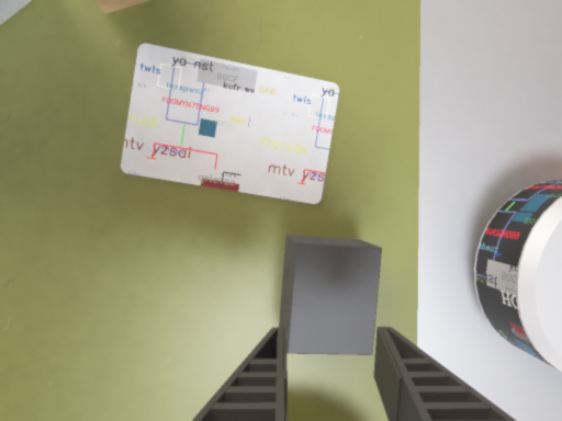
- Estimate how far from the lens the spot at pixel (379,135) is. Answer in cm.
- 17.1 centimeters
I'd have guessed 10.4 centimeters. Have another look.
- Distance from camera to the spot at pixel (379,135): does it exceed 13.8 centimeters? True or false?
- true
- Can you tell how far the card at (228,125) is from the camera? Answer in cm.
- 16.1 centimeters
